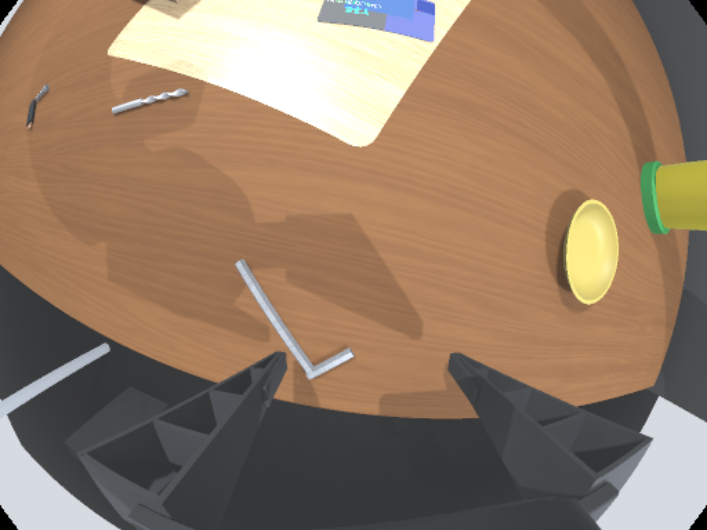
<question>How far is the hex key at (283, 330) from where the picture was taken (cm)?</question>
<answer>14.9 cm</answer>
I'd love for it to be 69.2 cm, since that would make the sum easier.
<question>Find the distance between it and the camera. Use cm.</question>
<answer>14.9 cm</answer>
